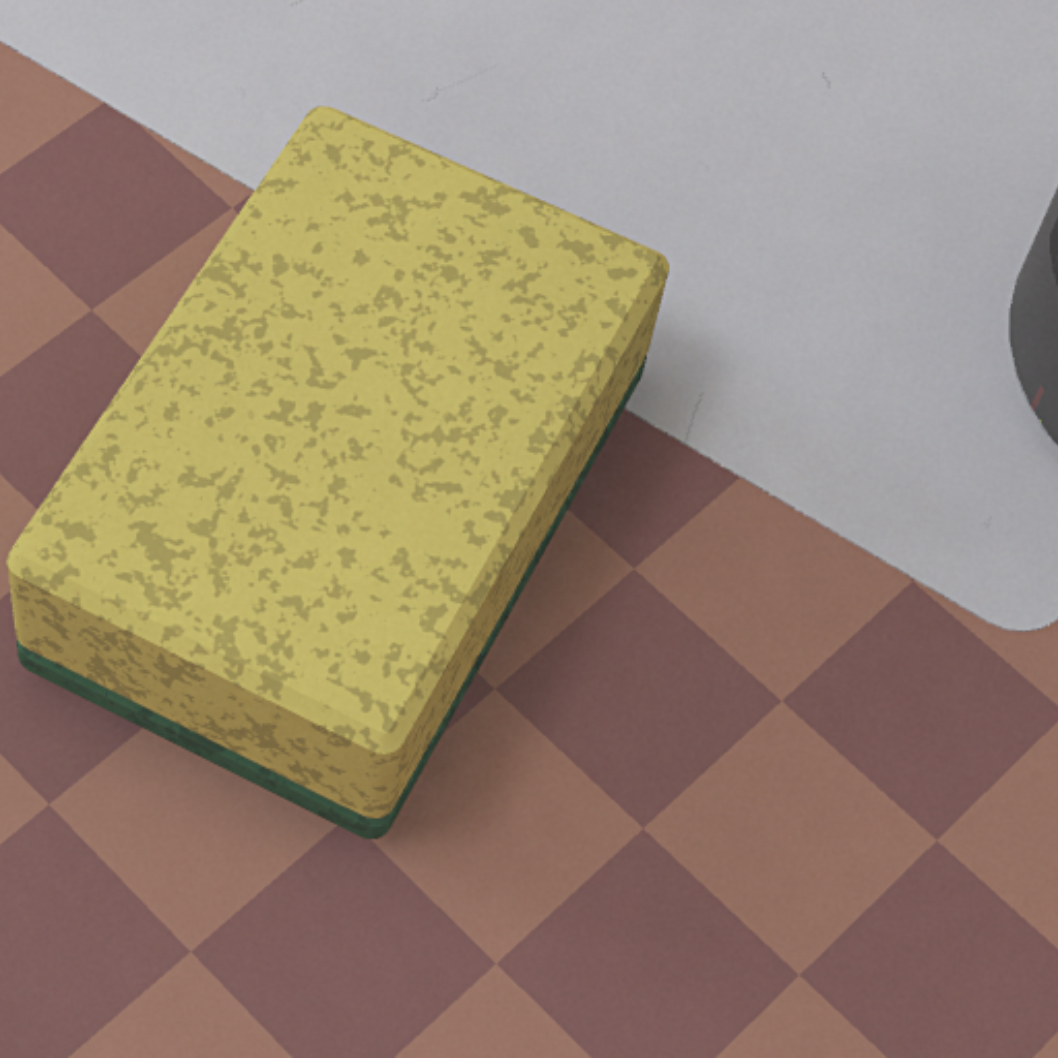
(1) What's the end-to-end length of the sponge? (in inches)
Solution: I'd put the sponge at 3.6 inches.
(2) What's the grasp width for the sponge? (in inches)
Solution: 2.4 inches
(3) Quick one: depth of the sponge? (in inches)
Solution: Around 14.6 inches.
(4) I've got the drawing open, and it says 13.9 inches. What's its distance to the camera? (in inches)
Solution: 13.9 inches, as you mentioned.
